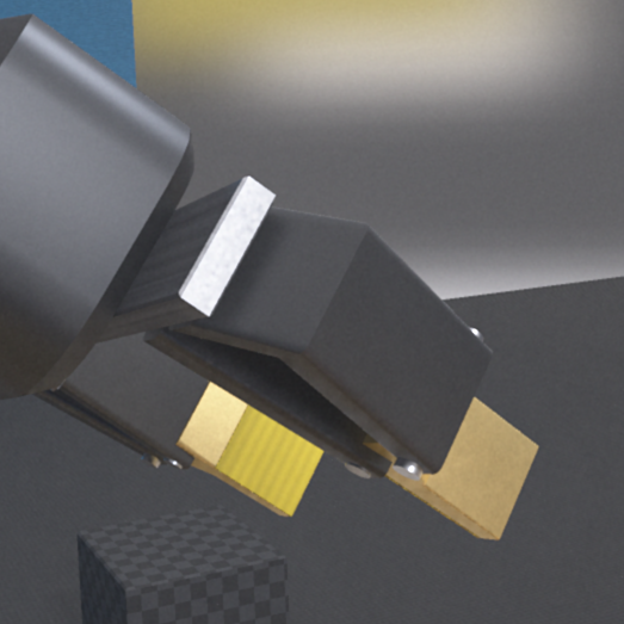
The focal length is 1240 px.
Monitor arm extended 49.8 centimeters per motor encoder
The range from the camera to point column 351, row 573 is 260.4 centimeters.
